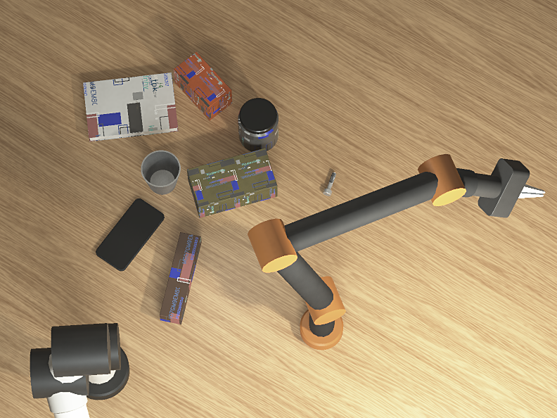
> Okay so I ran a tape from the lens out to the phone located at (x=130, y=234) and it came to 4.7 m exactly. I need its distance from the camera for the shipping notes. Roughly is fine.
4.7 m.
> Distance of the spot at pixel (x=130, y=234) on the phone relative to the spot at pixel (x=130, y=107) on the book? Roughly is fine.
0.3 m.
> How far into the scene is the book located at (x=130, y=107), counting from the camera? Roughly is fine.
4.8 m.
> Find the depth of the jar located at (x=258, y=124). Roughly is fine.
4.7 m.
